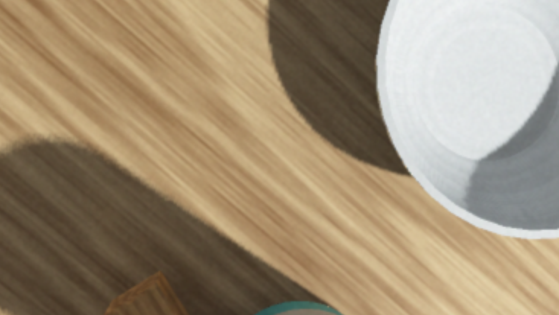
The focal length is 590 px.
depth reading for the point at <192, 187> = 0.24 metres
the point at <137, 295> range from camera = 0.21 metres
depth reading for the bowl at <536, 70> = 0.26 metres
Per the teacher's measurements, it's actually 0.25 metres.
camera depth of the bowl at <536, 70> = 0.25 metres
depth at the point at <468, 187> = 0.23 metres
